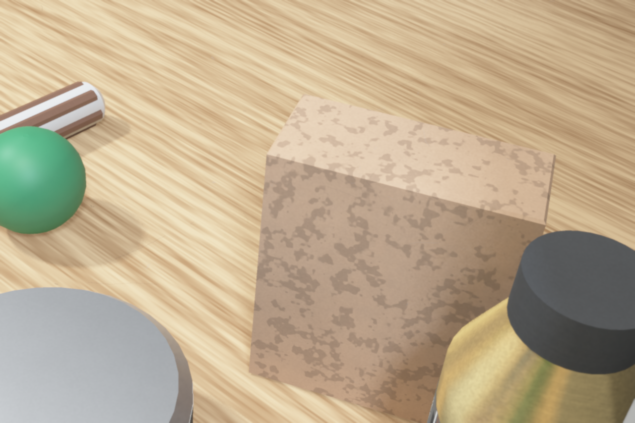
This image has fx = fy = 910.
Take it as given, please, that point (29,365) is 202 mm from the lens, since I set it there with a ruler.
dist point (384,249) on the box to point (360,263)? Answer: around 8 mm
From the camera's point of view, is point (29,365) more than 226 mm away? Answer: no
